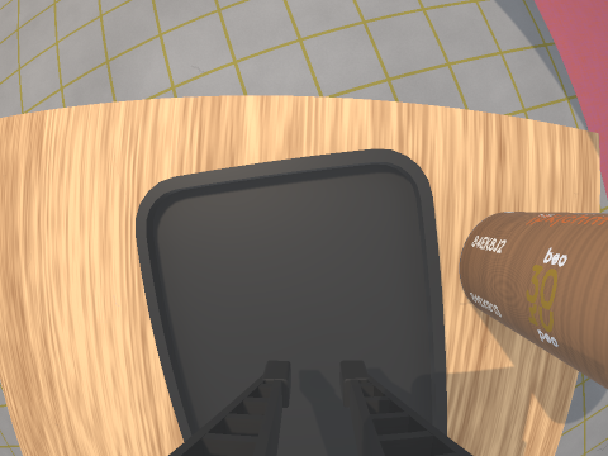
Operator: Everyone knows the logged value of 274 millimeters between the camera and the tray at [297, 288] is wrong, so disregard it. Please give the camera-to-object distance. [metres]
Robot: 0.169 metres.
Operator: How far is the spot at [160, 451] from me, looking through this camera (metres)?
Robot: 0.18 metres.
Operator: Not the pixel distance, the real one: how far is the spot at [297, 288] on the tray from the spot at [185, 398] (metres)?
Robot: 0.085 metres.
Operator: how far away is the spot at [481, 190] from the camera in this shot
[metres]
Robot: 0.166 metres.
